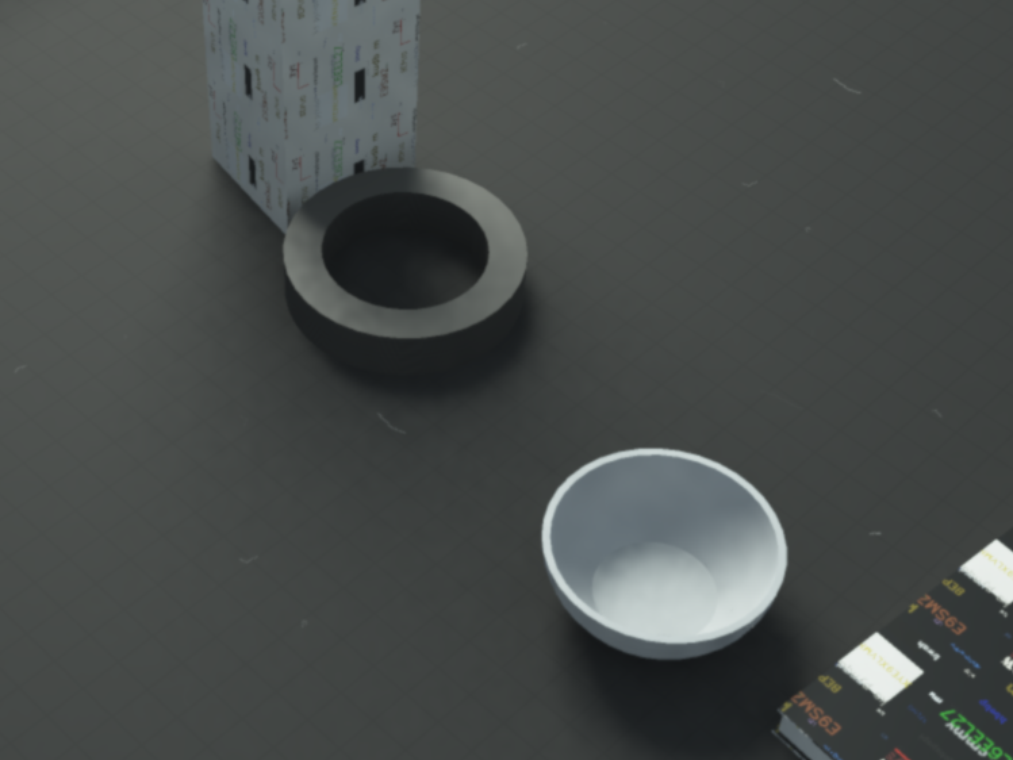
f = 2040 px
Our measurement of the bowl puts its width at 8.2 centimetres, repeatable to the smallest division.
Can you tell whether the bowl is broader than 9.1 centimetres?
no
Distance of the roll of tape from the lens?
about 77.7 centimetres
